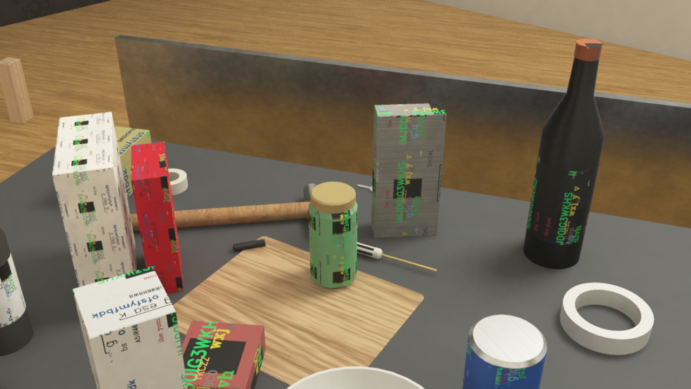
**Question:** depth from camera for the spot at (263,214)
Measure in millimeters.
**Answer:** 1040 mm

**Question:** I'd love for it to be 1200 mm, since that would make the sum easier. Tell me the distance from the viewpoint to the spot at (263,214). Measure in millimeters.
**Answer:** 1040 mm

